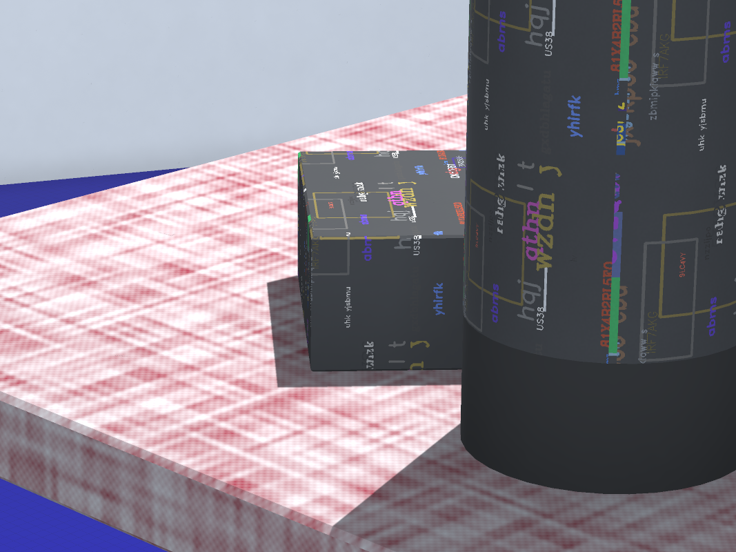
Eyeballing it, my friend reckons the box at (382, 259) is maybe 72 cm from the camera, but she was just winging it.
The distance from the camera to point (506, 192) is 82 cm.
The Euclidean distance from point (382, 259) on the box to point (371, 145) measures 26.5 cm.
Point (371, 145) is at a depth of 117.5 cm.
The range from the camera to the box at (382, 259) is 91.5 cm.
